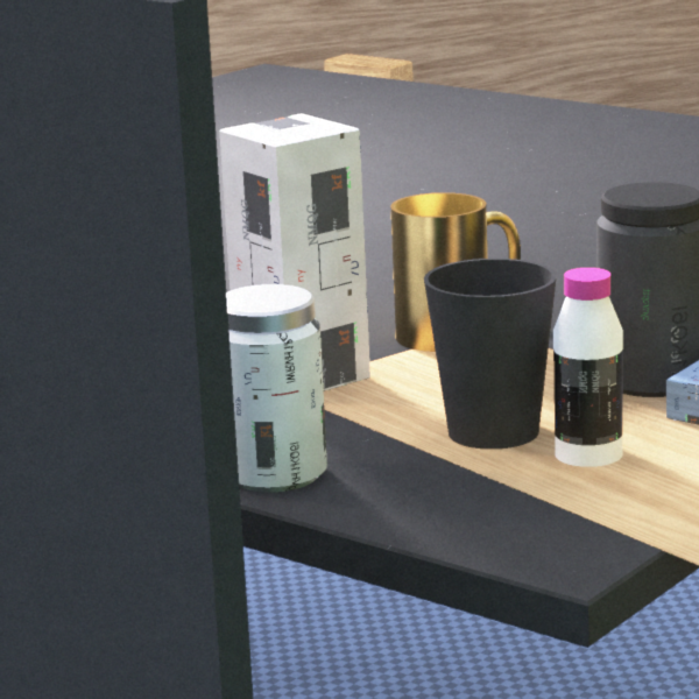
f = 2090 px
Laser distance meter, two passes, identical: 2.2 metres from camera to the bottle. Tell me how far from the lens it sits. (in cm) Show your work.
Distance = 220.0 cm (given)
So the depth is 220.0 cm.
